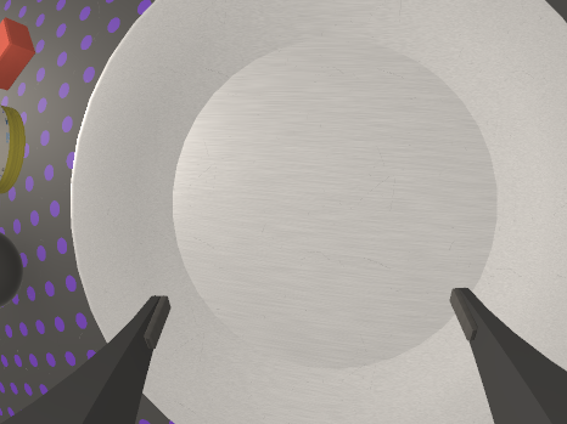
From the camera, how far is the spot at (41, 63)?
about 0.237 m
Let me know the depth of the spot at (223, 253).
about 0.189 m
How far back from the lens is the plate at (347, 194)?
about 0.171 m
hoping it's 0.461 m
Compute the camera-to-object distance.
about 0.171 m
